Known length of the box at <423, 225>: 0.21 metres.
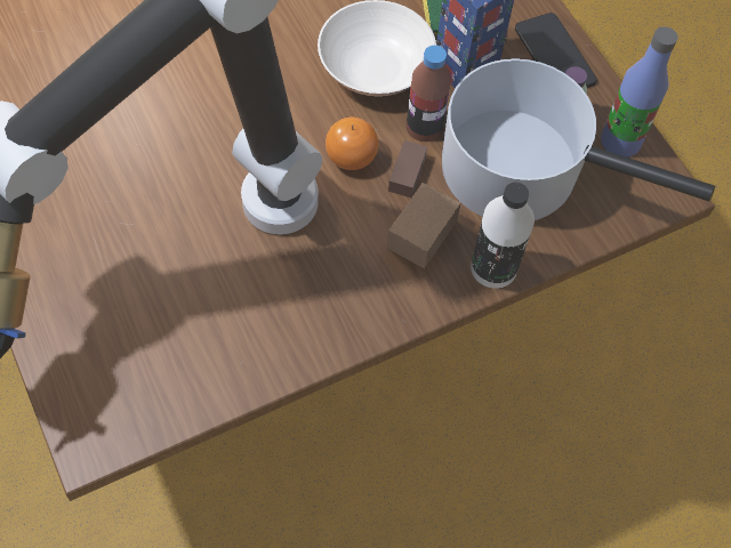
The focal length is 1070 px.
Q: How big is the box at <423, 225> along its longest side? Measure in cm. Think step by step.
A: True span ≈ 21.0 cm (given)
So the length is 21.0 cm.
